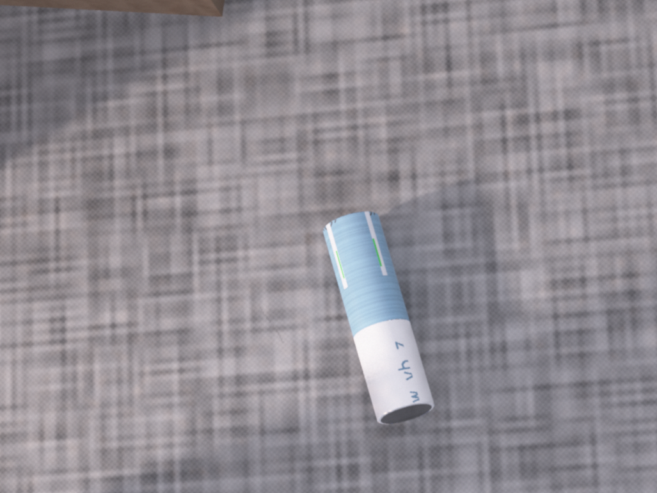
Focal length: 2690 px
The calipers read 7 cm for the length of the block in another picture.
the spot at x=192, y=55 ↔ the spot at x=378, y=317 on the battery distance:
12 cm.
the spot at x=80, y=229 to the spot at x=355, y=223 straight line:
10 cm.
